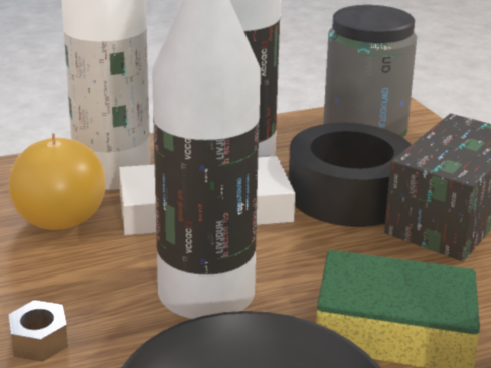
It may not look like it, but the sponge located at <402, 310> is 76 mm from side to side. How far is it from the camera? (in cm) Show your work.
Actual span ≈ 7.6 cm (your figure)
Edges: (392, 361), (406, 260)
Span in the image = √((406 − 392)² + (361 − 260)²) = 102 px
Focal length ≈ 870 px
Depth = focal length × actual span / span in the image = 870 × 7.6 / 102 = 64.8 cm
